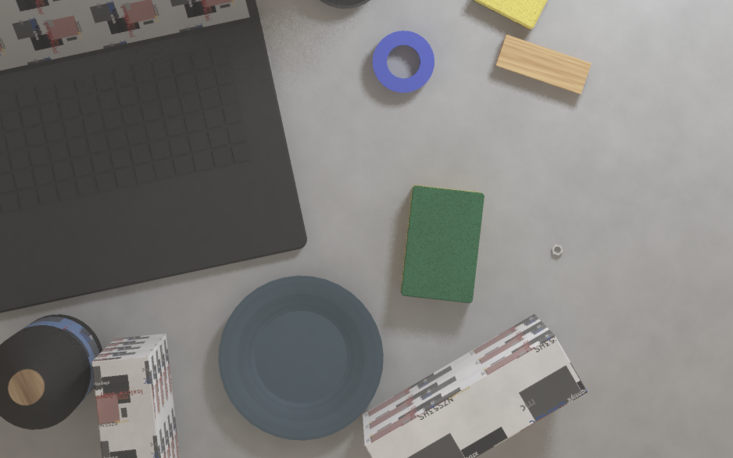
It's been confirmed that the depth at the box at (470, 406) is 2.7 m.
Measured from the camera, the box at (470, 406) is 2.7 m away.
